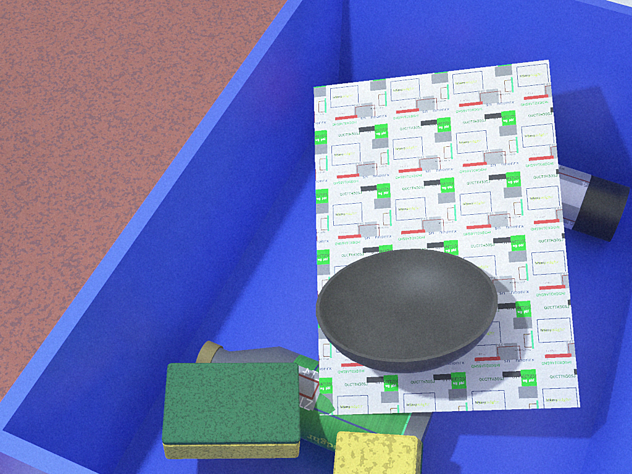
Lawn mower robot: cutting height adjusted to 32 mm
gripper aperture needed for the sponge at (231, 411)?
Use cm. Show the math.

Depth ≈ 70.8 cm
Edges: (230, 362), (231, 457)
Size in pixels = √((231 − 230)² + (457 − 362)²) = 95 px
Focal length ≈ 880 px
True size = depth × size in pixels / focal length = 70.8 × 95 / 880 = 7.6 cm
